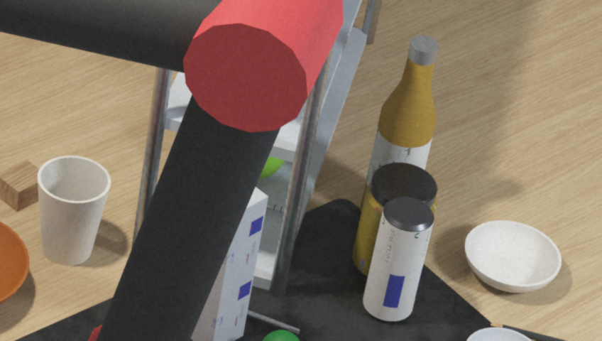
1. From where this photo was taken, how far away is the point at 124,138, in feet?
I'd say 8.5 ft.
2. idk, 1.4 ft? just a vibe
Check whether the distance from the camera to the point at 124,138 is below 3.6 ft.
nope
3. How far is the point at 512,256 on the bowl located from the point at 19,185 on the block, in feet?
Around 1.8 ft.
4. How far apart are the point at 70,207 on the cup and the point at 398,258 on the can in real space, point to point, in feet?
1.1 ft
